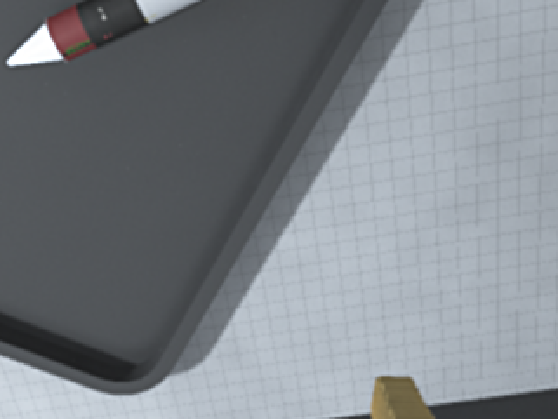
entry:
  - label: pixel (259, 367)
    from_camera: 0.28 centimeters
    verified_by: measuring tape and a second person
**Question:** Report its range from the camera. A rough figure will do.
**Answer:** Roughly 37 centimeters. The 0.28 centimeters figure must have the wrong number or unit.

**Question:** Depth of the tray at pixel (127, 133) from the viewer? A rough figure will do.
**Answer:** 30 centimeters.

